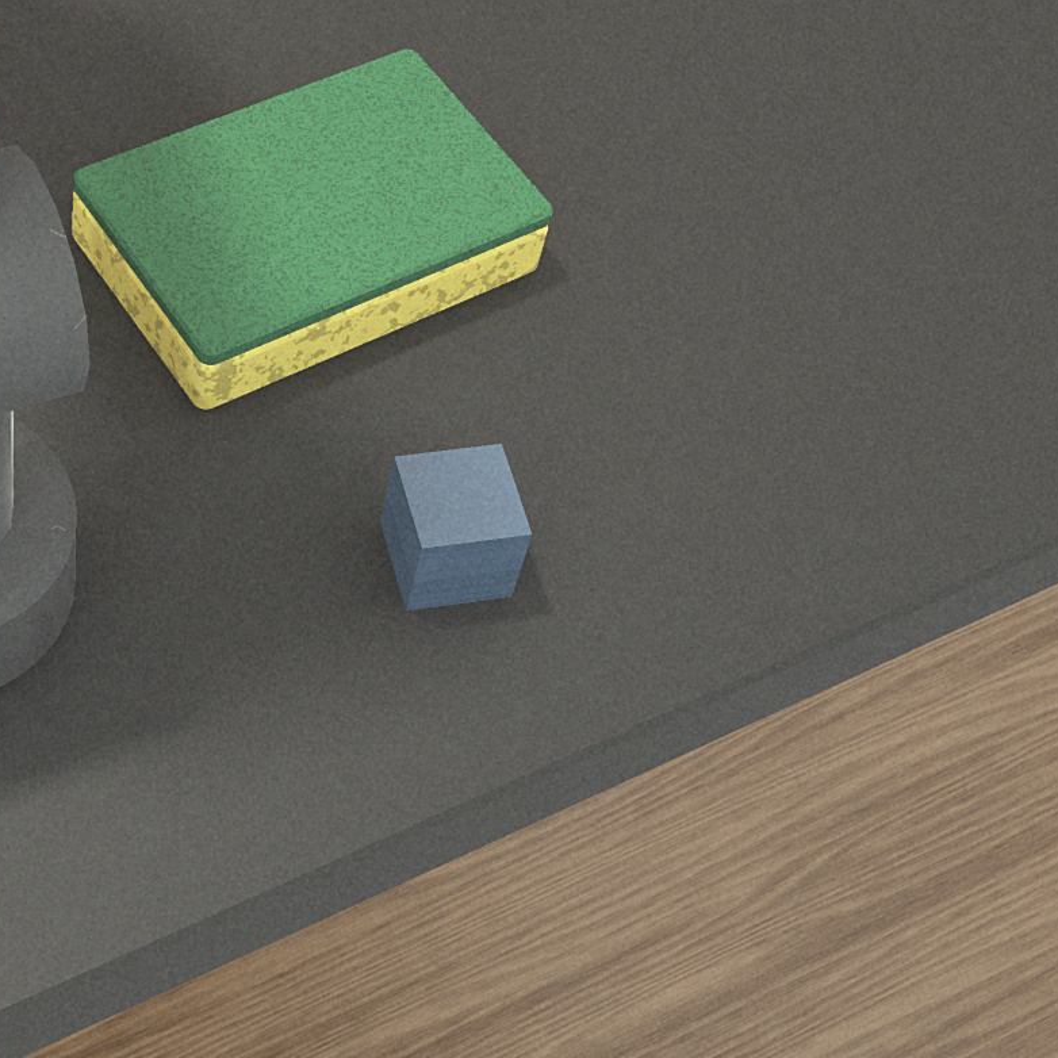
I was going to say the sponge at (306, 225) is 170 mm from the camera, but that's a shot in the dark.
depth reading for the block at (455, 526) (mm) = 522
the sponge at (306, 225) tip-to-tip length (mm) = 115
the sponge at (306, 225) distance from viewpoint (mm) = 578
